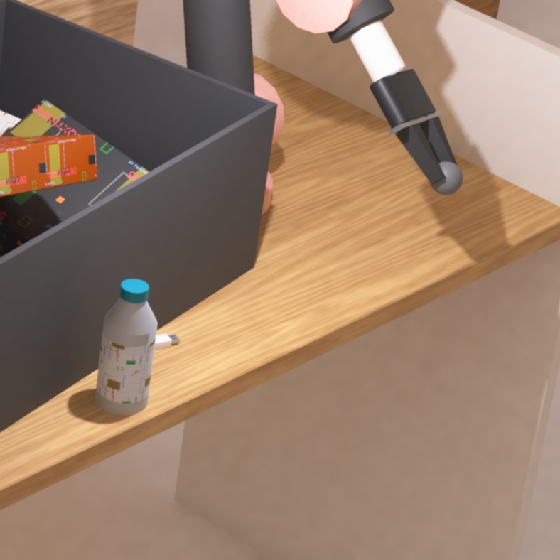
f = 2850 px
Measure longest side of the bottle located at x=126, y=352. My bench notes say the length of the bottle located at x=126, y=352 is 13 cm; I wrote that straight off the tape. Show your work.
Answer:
Actual size = 13.0 cm (your figure)
So the length is 13.0 cm.
